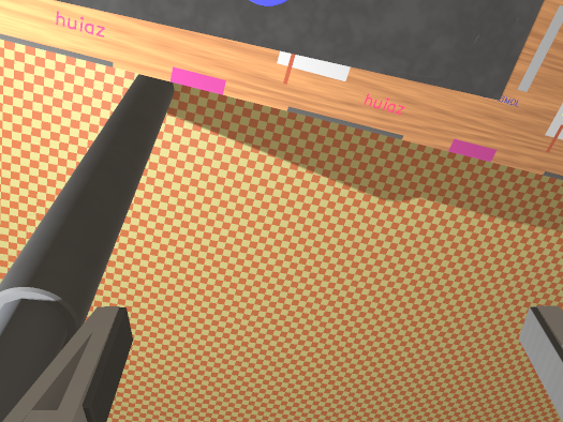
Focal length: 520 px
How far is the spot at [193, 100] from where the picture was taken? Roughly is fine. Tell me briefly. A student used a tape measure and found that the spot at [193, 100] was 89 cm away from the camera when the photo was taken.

Based on your figure, 89 cm.

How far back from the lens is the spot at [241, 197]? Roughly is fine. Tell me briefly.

That's 99 cm.

